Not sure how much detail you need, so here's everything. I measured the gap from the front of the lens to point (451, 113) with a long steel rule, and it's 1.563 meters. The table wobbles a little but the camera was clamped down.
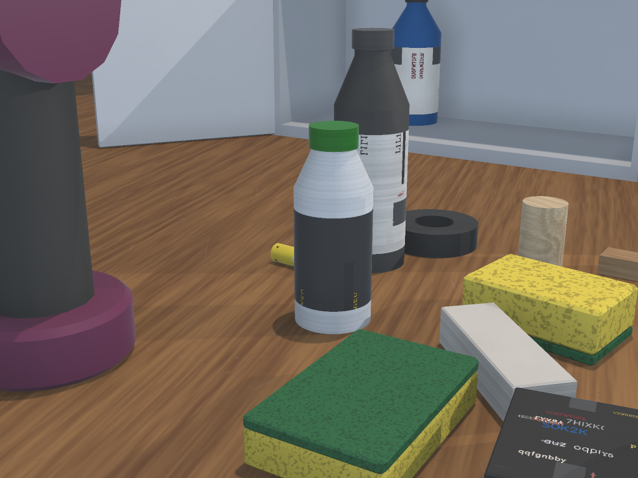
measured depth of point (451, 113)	1.563 meters.
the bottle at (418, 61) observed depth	1.454 meters.
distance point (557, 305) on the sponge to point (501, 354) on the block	0.089 meters.
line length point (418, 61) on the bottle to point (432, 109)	0.094 meters.
